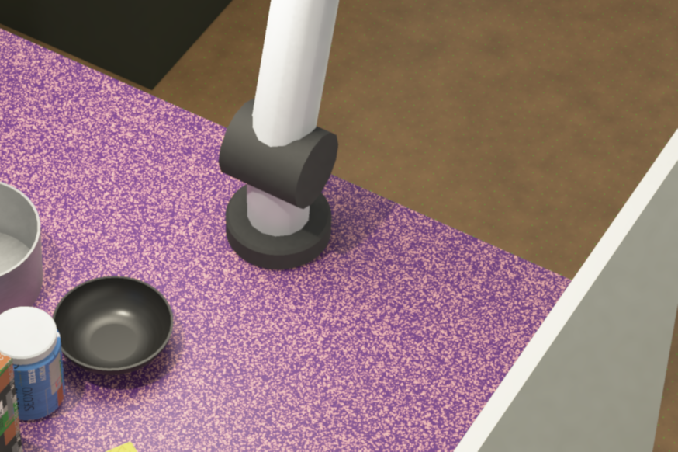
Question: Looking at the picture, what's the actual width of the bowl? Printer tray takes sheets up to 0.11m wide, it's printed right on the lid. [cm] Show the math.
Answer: Depth ≈ 318.0 cm
Endpoints: (60, 340), (171, 308)
Size in the image = sqrt((171 - 60)^2 + (340 - 308)^2) = 116 px
Focal length ≈ 2630 px
True size = depth * size in the image / focal length = 318.0 * 116 / 2630 = 14.0 cm
